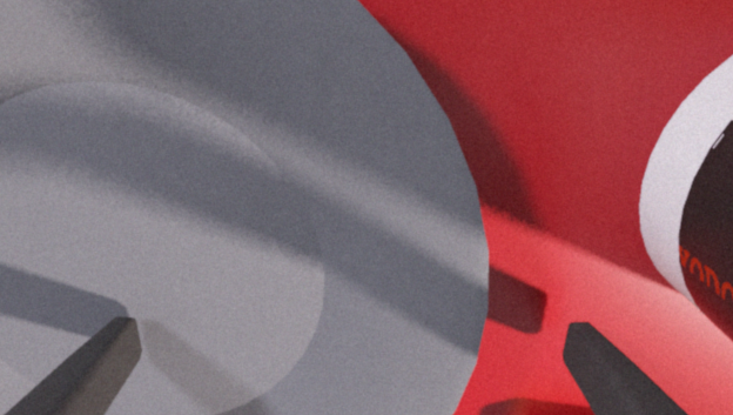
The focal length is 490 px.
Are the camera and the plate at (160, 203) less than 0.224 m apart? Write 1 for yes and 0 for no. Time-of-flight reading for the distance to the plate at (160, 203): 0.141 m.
1
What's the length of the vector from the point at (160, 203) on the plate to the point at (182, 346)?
0.05 m
